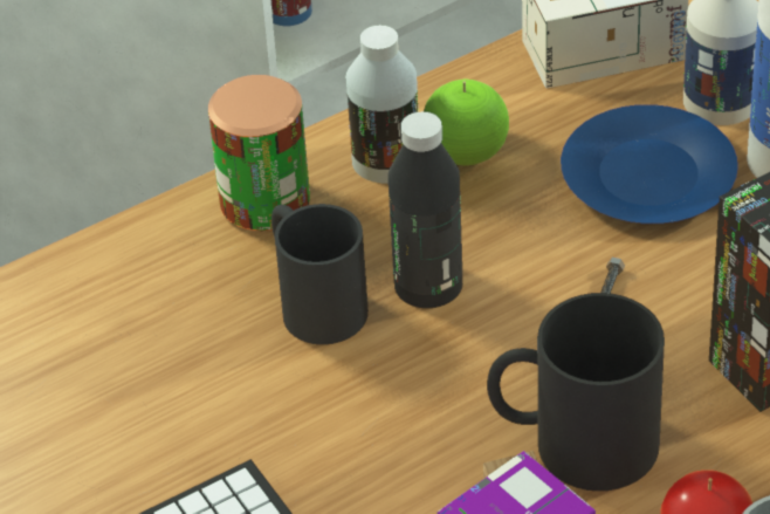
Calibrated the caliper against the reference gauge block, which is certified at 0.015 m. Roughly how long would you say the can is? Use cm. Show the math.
Depth ≈ 188.5 cm
Endpoints: (252, 75), (266, 230)
Apparent span = √((266 − 252)² + (230 − 75)²) = 156 px
Focal length ≈ 2350 px
True span = depth × apparent span ÷ focal length = 188.5 × 156 ÷ 2350 = 12.5 cm
